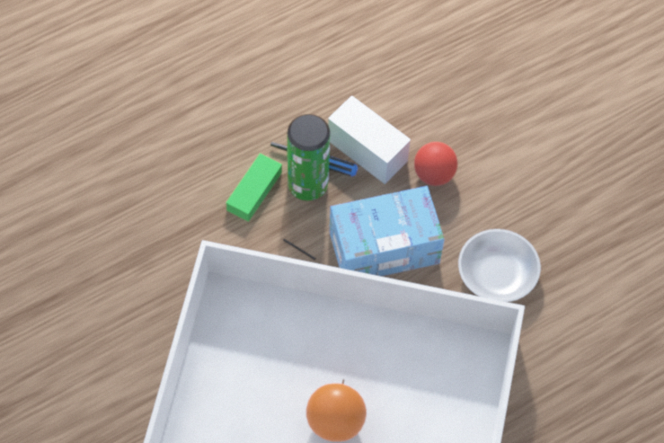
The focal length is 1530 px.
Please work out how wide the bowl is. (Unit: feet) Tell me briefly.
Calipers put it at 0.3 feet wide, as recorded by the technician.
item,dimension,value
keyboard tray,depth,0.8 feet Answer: The width across the bowl works out to 0.3 feet.
